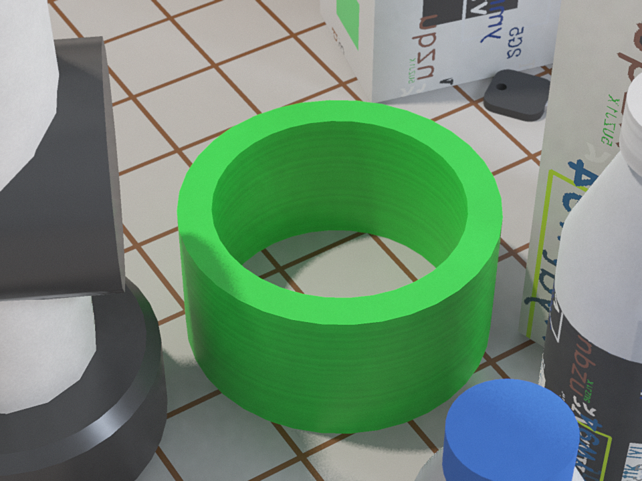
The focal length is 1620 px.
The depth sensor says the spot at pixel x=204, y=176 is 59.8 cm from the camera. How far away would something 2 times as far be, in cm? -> That would be 119.6 cm.
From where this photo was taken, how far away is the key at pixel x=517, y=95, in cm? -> 71.6 cm.
